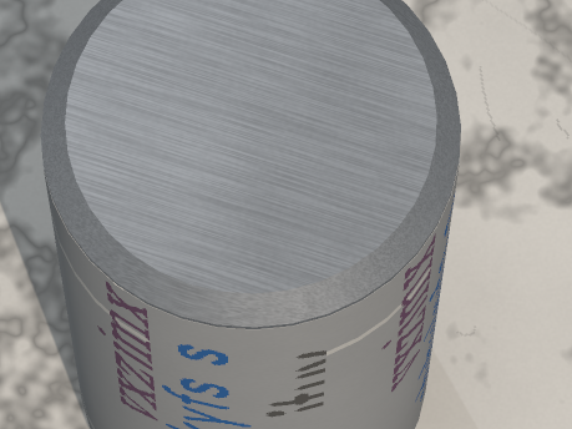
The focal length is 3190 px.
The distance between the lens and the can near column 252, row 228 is 49cm.
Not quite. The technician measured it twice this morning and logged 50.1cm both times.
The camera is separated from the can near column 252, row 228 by 50.1cm.
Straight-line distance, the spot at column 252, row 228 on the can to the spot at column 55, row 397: 13.1cm.
